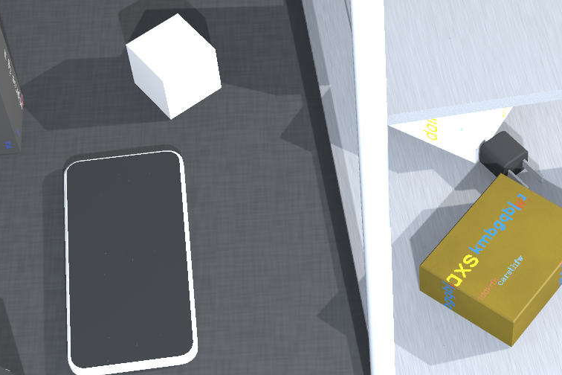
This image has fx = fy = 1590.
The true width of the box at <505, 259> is 7.1 cm.
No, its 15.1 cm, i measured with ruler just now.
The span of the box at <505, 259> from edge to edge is 15.1 cm.
